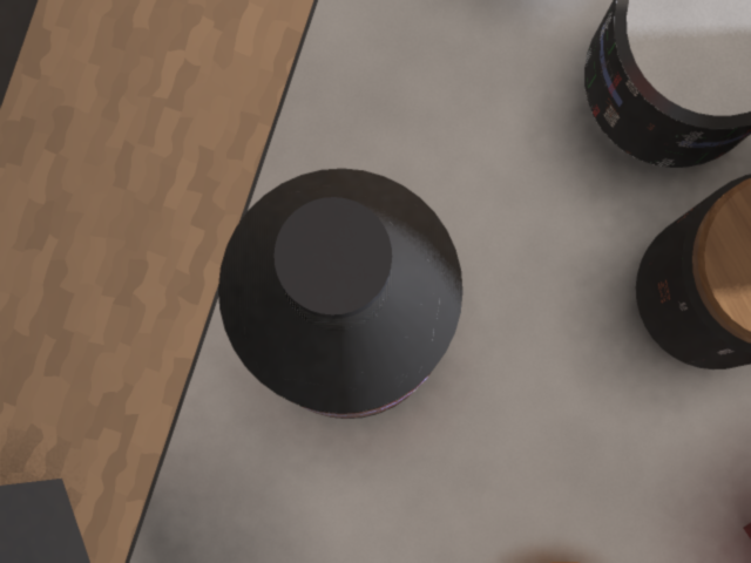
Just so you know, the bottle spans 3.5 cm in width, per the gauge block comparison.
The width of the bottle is 3.5 cm.
